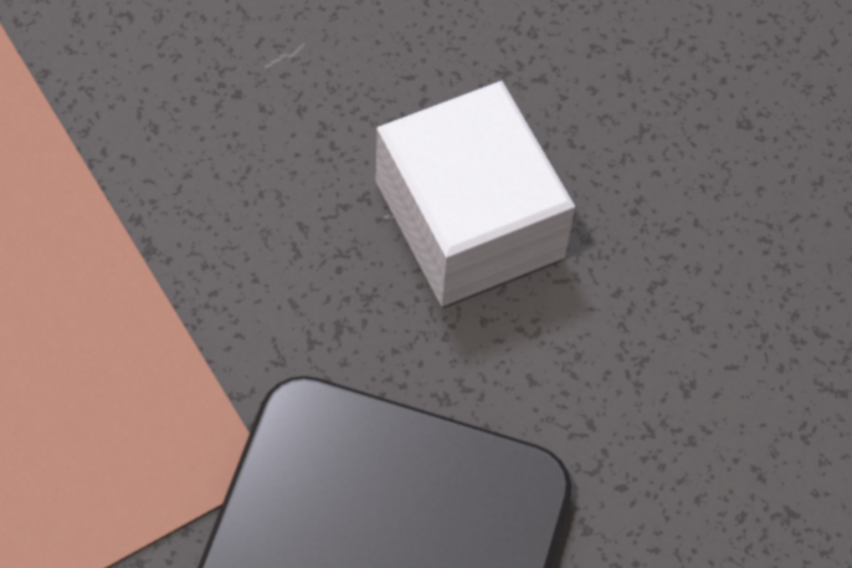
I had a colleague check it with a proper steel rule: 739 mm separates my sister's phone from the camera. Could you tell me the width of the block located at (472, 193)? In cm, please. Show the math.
Distance from the camera ≈ 43.4 cm
Opposite edges: (401, 227), (544, 155)
Span in pixels = √((544 - 401)² + (227 - 155)²) = 160 px
Focal length ≈ 1930 px
Actual span = distance from the camera × span in pixels / focal length = 43.4 × 160 / 1930 = 3.6 cm
